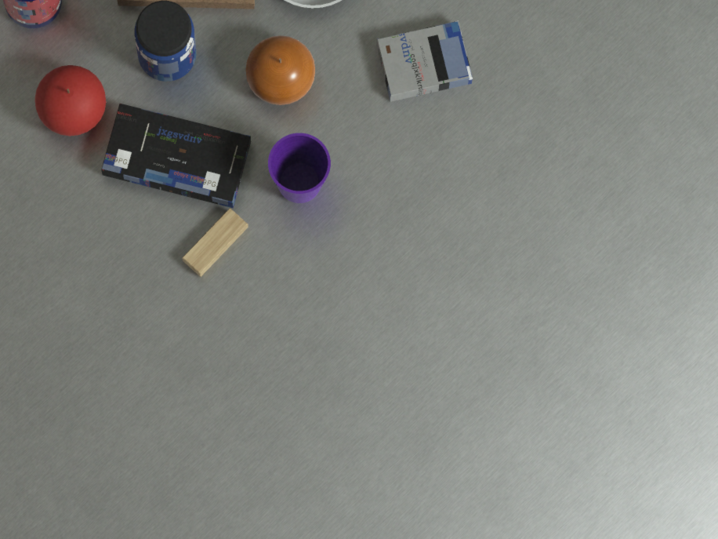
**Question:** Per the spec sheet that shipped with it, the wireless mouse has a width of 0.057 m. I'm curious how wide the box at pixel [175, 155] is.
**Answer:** around 0.08 m

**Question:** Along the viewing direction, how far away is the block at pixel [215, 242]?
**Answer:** around 4.4 m

